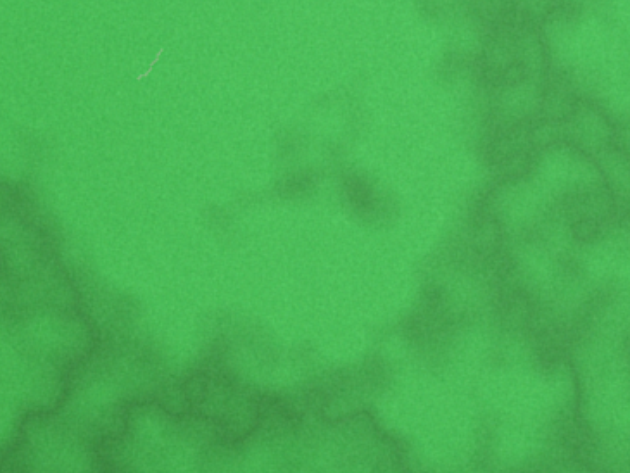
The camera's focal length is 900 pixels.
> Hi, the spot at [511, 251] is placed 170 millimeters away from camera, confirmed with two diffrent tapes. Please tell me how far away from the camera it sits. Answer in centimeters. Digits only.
17
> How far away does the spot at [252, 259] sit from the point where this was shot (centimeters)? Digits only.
16.8
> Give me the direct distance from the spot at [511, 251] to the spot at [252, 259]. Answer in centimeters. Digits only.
4.9
